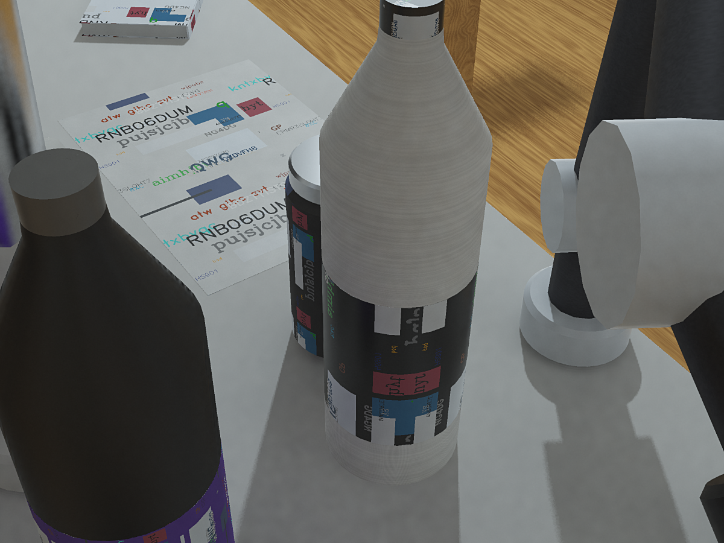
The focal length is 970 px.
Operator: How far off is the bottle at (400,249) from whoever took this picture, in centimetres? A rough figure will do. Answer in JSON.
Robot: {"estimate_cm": 48}
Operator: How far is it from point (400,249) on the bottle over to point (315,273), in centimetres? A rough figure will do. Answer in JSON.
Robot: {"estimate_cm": 16}
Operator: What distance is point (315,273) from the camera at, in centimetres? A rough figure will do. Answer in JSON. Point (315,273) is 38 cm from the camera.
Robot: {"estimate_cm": 38}
